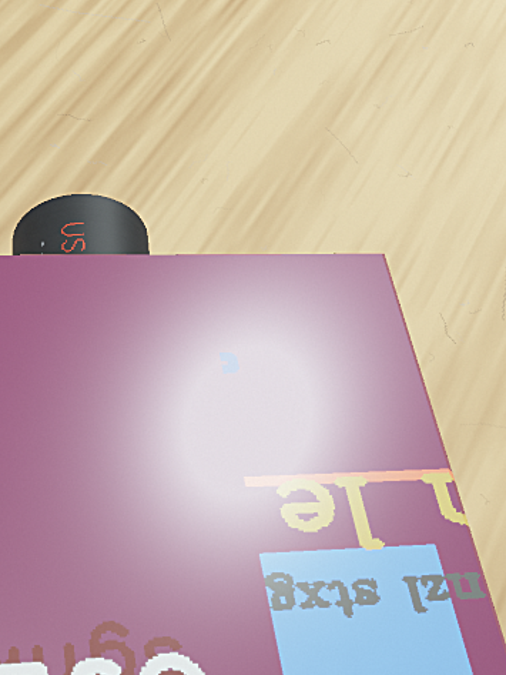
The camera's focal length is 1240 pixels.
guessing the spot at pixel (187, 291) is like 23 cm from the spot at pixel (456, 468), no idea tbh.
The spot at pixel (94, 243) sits 22 cm from the camera.
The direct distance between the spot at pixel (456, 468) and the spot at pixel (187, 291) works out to 10 cm.
